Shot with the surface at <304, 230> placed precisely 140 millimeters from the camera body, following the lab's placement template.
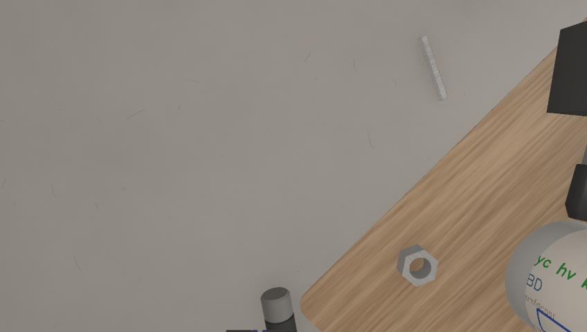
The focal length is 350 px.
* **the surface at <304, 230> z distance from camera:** 140 millimeters
